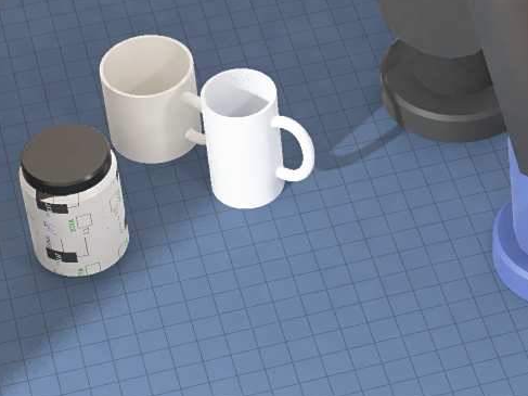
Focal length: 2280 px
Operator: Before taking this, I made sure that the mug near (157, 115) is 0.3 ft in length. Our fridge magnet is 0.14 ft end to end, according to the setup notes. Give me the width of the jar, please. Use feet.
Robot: 0.2
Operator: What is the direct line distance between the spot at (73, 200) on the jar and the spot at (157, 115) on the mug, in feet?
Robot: 0.4
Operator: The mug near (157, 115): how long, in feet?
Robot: 0.3
